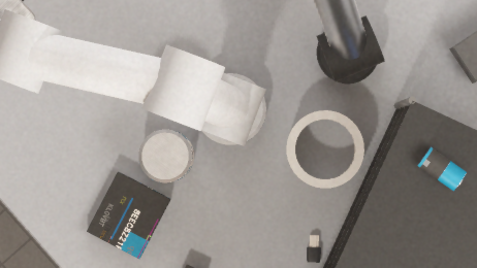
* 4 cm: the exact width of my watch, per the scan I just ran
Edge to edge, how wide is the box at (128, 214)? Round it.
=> The span of the box at (128, 214) from edge to edge is 7 cm.
